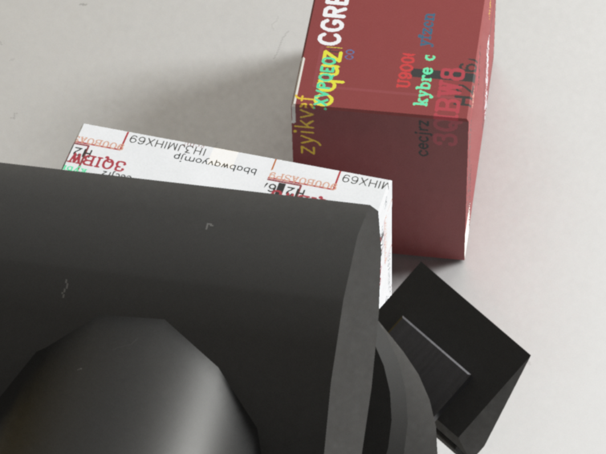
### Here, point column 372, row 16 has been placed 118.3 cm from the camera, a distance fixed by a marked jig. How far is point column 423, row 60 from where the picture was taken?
about 116.4 cm

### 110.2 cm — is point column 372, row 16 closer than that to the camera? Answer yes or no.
no

